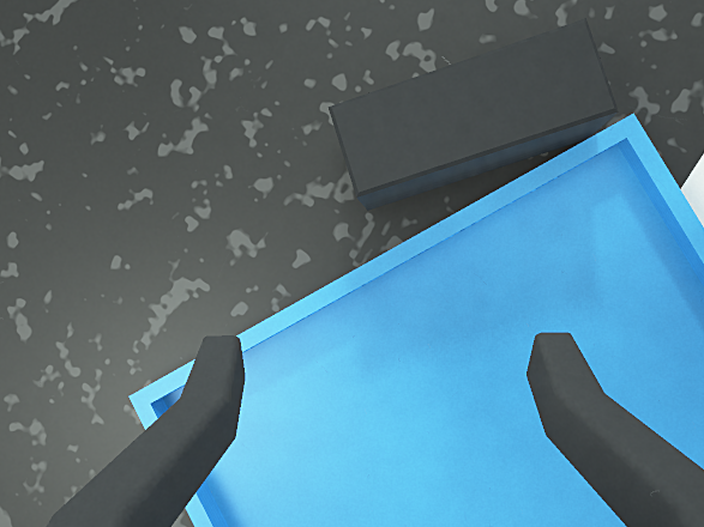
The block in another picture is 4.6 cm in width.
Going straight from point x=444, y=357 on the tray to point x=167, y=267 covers 11 cm.
